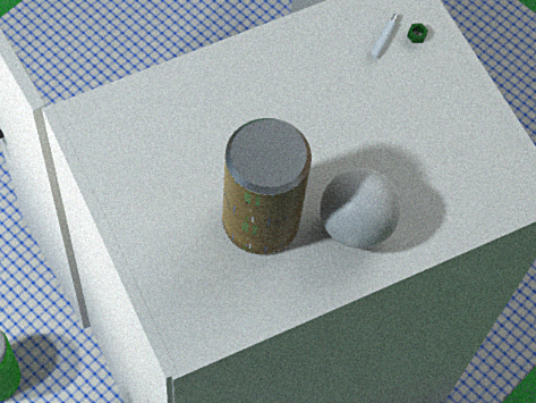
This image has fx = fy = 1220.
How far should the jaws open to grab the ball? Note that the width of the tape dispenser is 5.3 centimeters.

6.5 centimeters

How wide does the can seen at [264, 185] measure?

6.3 centimeters

